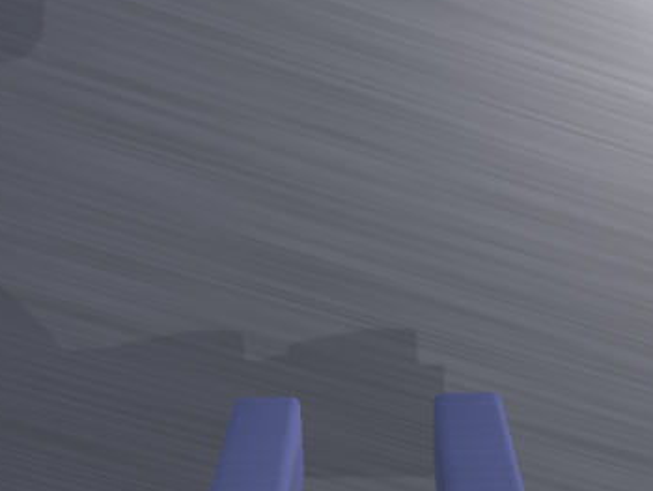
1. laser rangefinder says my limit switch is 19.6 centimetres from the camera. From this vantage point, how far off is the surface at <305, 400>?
12.7 centimetres
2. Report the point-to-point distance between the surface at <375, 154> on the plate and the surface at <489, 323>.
3.1 centimetres
